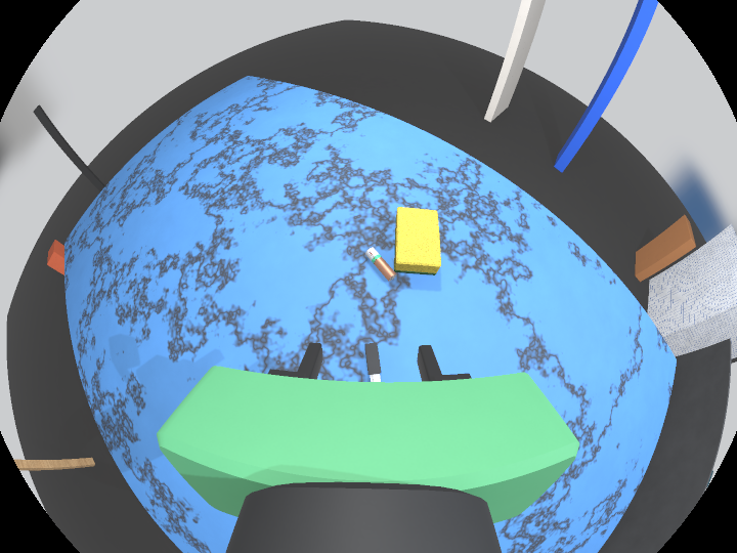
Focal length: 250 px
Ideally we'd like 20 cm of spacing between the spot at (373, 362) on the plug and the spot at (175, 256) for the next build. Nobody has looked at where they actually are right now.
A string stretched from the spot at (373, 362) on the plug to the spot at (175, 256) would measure 37.8 cm.
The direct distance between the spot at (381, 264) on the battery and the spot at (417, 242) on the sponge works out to 5.5 cm.
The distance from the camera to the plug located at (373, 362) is 27.8 cm.
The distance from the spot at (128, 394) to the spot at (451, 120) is 203.7 cm.
